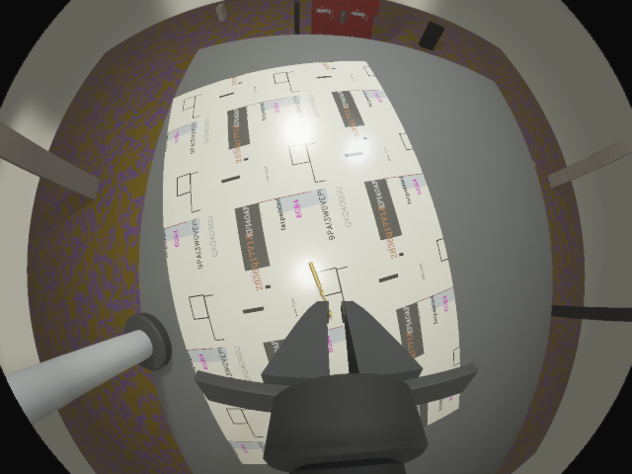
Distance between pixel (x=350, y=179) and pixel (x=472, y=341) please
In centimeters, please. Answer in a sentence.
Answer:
In the real scene, pixel (x=350, y=179) and pixel (x=472, y=341) are separated by 32.7 centimetres, point to point.
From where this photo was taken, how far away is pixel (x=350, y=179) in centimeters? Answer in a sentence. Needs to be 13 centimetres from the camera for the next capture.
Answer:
Pixel (x=350, y=179) sits 27.8 centimetres from the camera.
